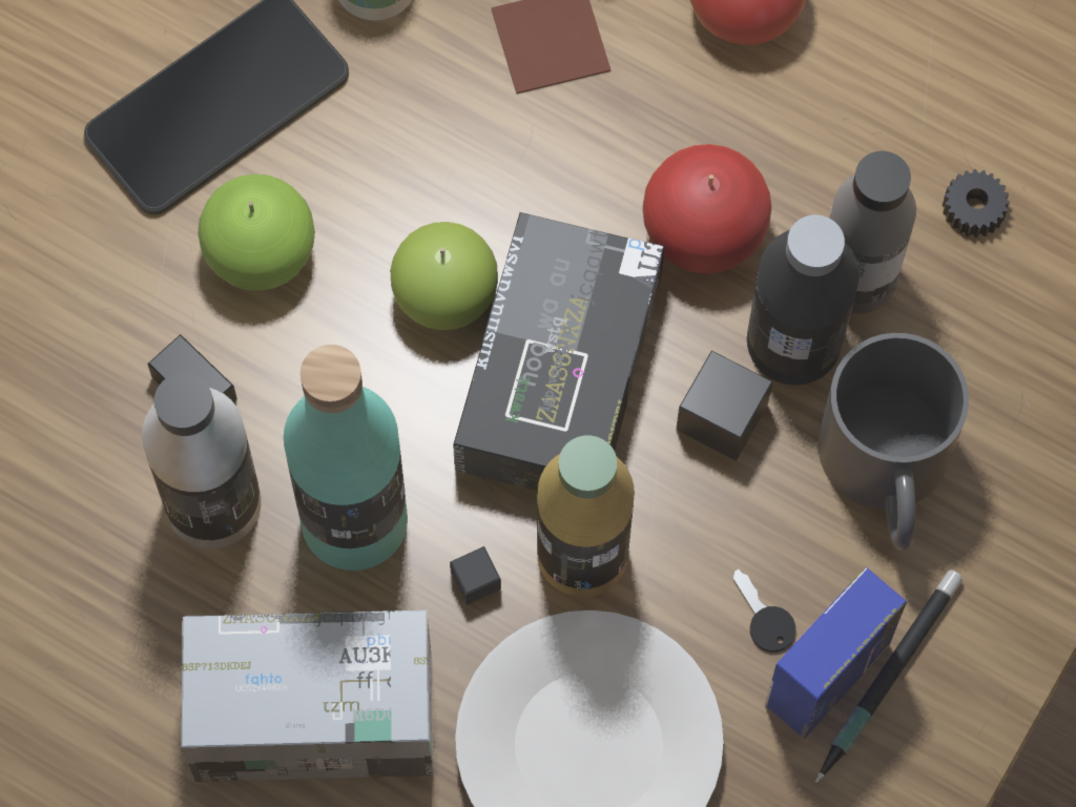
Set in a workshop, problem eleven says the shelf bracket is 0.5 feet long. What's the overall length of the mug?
0.3 feet
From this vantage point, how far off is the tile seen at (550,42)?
6.1 feet
